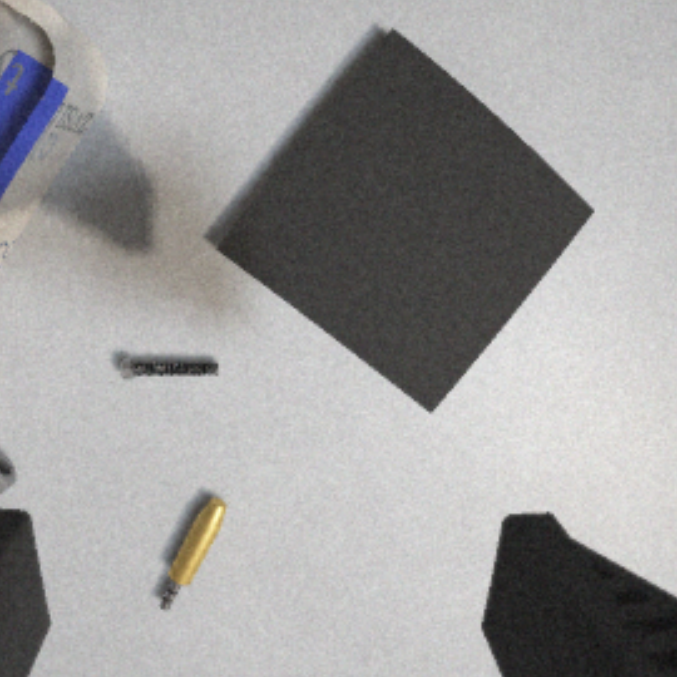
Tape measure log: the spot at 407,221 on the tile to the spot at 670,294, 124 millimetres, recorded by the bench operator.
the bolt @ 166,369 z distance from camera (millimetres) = 236
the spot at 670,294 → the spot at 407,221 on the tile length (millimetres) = 124
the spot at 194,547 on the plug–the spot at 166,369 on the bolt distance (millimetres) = 75
